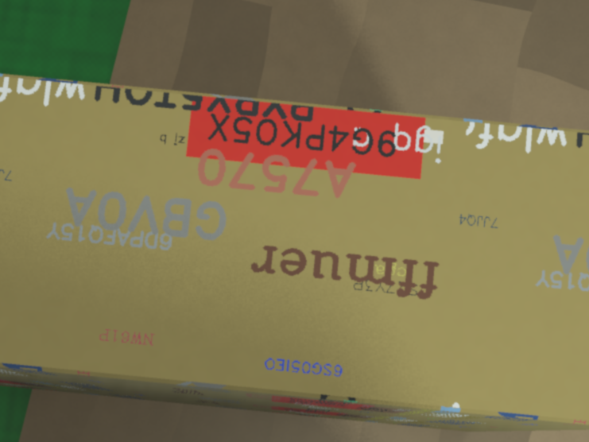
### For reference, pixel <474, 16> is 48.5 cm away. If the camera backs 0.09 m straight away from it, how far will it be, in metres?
0.575

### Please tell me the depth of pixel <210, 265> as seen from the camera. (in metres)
0.255

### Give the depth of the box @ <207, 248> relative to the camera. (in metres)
0.256

